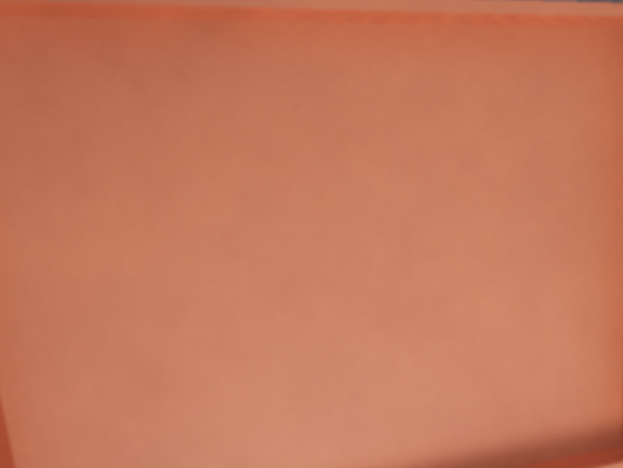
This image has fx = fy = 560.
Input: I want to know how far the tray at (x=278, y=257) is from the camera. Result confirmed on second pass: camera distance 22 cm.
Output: 22 cm.
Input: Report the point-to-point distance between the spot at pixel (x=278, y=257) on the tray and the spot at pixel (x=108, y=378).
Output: 7.6 cm.
